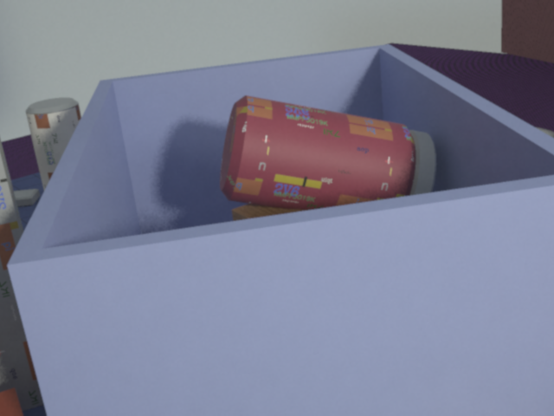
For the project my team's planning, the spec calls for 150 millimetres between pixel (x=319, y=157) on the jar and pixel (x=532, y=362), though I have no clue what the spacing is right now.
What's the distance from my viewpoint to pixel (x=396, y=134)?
504 millimetres
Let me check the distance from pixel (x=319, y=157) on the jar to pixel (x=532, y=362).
196 millimetres
